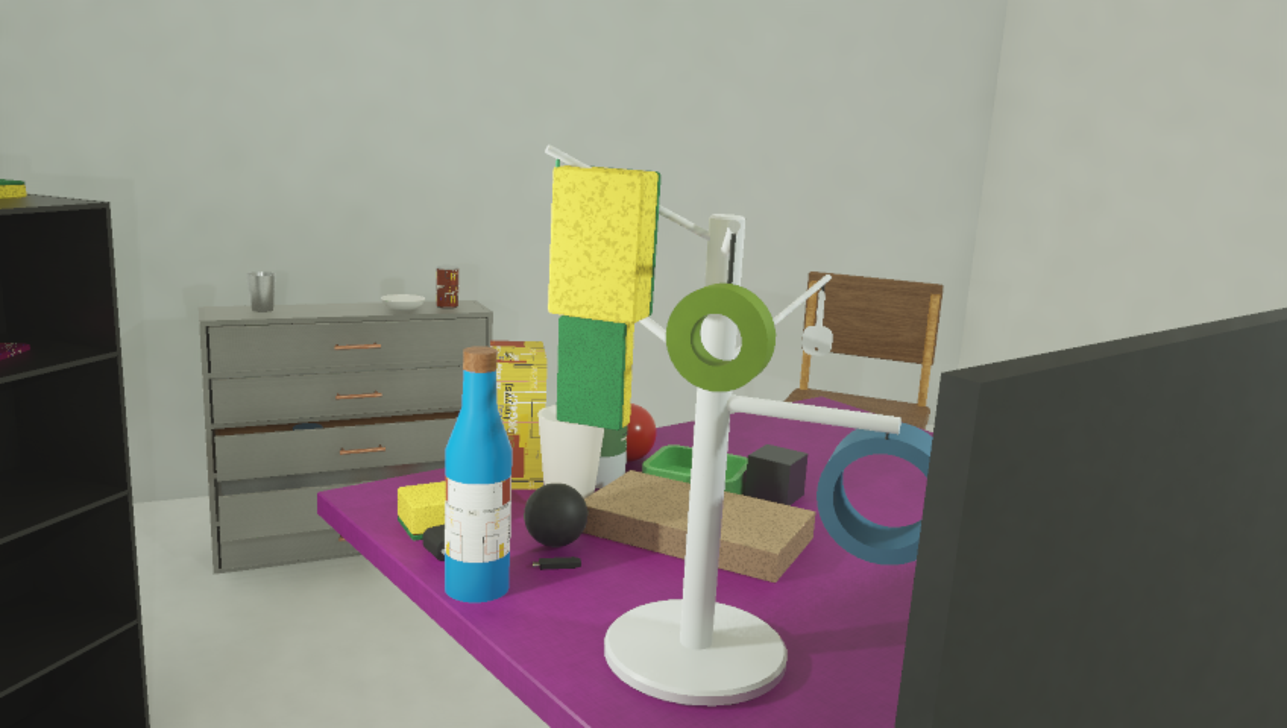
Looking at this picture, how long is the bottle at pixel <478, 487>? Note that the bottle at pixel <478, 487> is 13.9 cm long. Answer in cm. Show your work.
True size = 13.9 cm (from the question)
Answer: 13.9 cm
